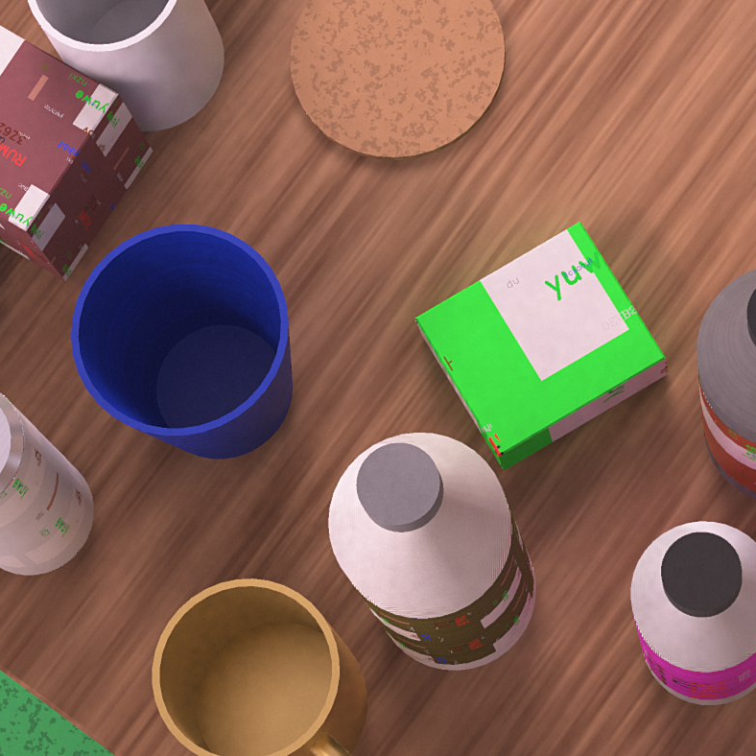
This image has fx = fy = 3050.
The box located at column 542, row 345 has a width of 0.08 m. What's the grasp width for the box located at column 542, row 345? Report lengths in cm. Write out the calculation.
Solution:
True span = 8.0 cm (your figure)
So the width is 8.0 cm.
